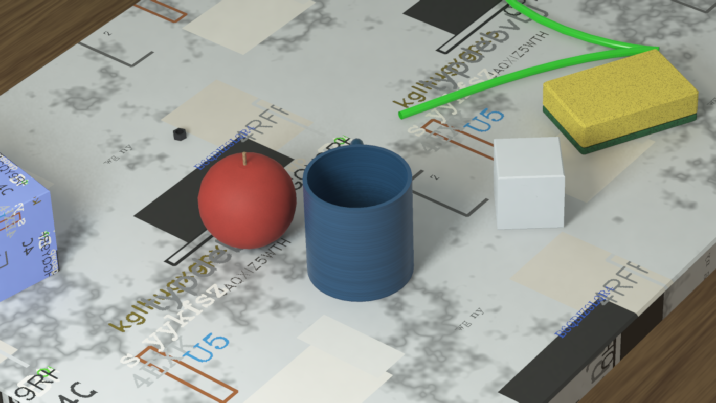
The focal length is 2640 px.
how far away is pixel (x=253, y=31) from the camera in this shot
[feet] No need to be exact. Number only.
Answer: 7
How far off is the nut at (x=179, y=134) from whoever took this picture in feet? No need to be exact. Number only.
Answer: 7
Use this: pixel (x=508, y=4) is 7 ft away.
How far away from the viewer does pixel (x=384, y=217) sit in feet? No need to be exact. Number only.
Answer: 6
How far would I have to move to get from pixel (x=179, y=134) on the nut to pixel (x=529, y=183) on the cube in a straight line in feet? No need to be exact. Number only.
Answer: 1
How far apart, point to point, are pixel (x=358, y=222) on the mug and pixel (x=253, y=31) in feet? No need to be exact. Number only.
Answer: 1
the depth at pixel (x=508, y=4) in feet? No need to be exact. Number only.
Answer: 7
